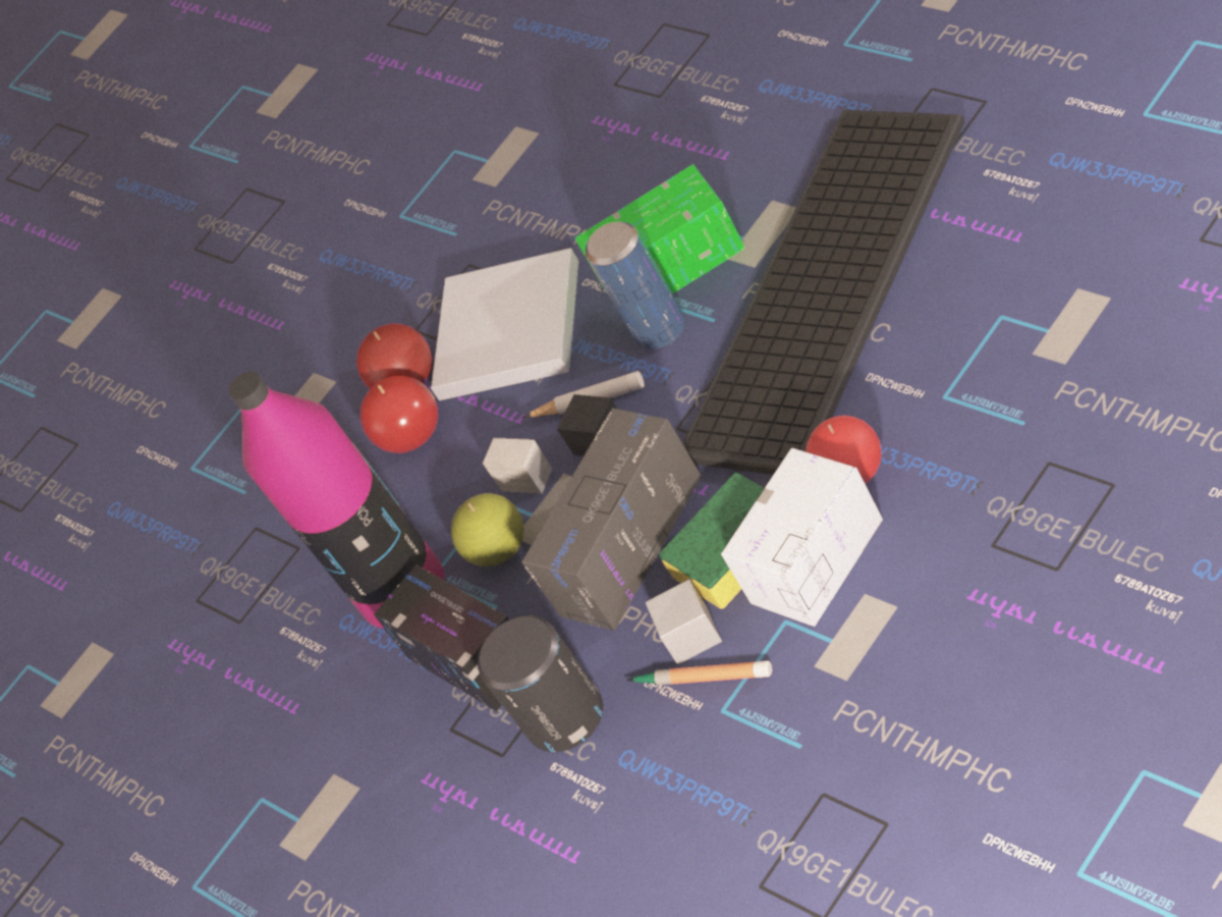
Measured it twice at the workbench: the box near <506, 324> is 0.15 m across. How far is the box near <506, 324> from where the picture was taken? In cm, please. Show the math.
Real size ≈ 15.0 cm (as stated)
Edges: (438, 339), (574, 309)
Size in the image = √((574 - 438)² + (339 - 309)²) = 139 px
Focal length ≈ 2530 px
Distance from the camera = focal length × real size / size in the image = 2530 × 15.0 / 139 = 273.0 cm
